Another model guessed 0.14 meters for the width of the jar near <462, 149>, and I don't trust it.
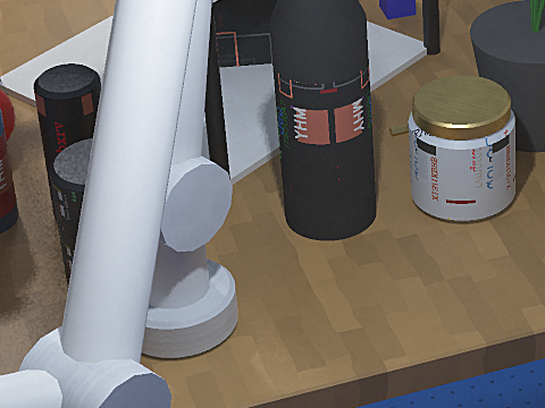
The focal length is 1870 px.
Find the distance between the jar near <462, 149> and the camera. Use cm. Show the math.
Real size ≈ 8.6 cm
Endpoints: (409, 148), (514, 148)
Size in the image = 514 − 409 = 105 px
Distance = focal length × real size / size in the image = 1870 × 8.6 / 105 = 153.2 cm
